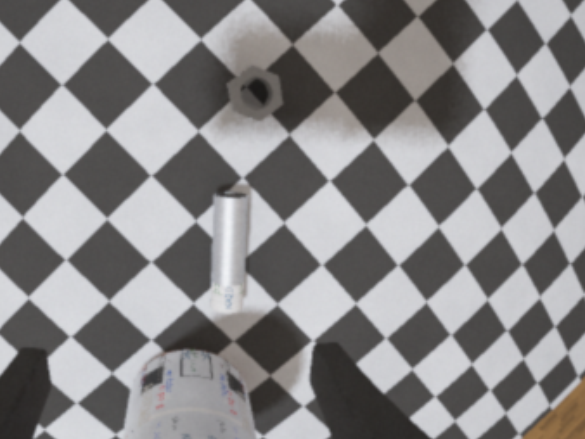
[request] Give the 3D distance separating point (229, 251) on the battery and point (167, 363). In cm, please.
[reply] ~7.6 centimeters
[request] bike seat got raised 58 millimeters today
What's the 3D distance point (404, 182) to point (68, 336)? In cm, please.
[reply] ~22.1 centimeters
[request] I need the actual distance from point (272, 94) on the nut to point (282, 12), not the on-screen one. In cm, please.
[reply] ~4.8 centimeters
